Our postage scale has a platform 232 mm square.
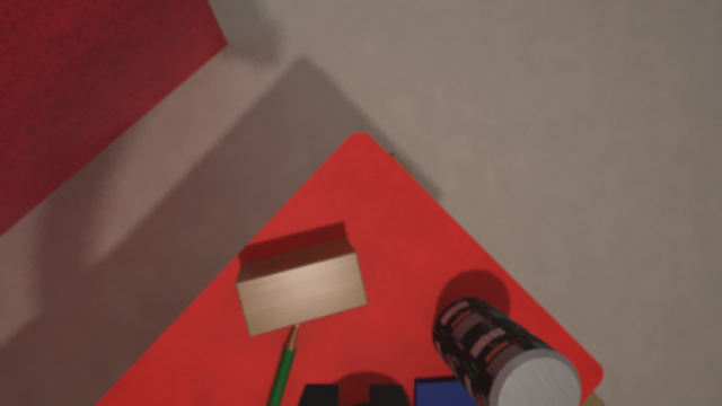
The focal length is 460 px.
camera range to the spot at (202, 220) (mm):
1135
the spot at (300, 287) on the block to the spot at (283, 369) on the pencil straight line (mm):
98
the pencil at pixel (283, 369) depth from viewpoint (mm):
386
